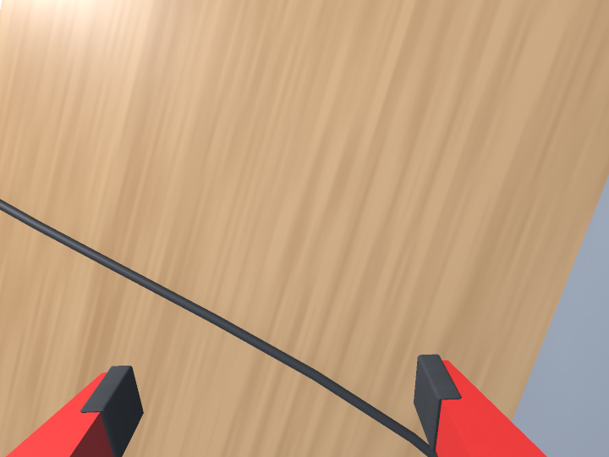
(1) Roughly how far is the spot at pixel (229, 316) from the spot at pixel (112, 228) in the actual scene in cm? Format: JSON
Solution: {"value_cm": 5.1}
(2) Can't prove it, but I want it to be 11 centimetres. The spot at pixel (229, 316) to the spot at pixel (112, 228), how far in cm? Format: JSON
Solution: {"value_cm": 5.1}
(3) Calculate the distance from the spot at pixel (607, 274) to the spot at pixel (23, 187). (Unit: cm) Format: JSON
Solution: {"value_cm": 19.4}
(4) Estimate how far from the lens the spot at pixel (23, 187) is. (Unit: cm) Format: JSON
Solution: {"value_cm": 12.7}
